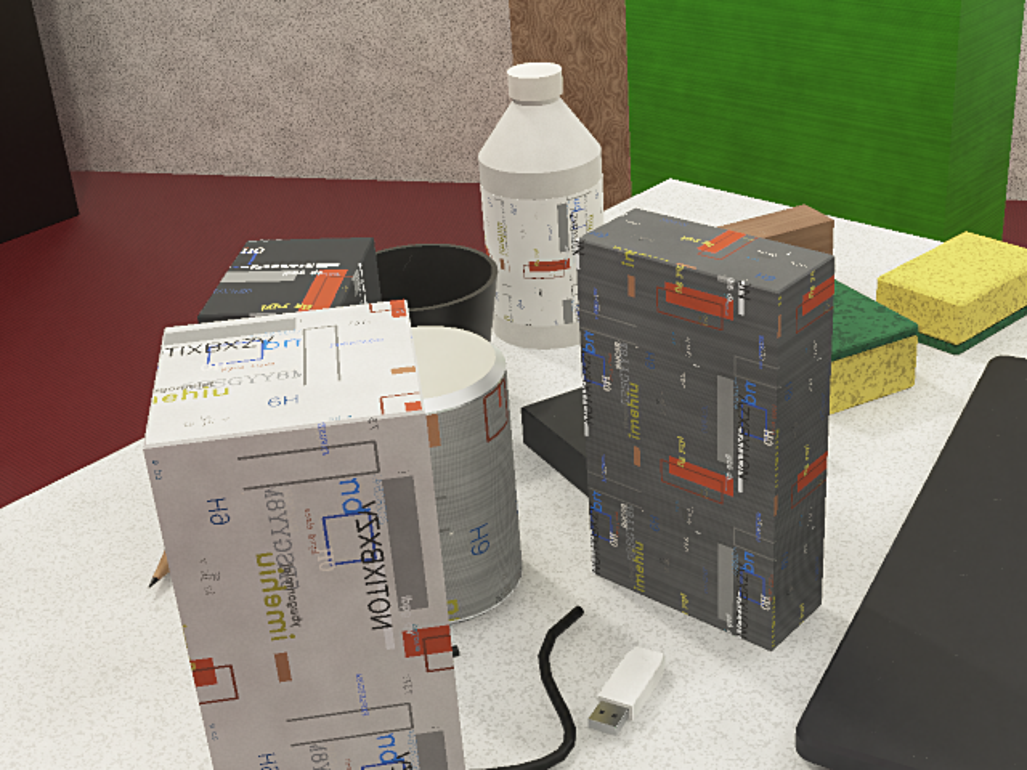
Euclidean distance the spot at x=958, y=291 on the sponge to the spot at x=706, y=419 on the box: 29.8 centimetres
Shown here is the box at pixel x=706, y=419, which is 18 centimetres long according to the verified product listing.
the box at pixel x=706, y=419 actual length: 18 centimetres
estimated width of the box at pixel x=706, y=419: 11 centimetres
